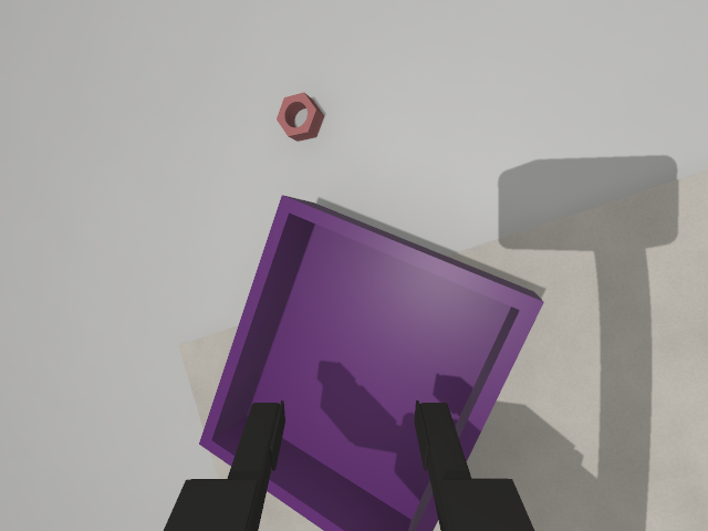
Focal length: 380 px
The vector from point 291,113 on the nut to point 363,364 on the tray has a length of 13.1 cm.
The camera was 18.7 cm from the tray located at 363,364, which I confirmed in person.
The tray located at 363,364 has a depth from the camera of 18.7 cm.
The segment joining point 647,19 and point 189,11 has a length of 22.5 cm.
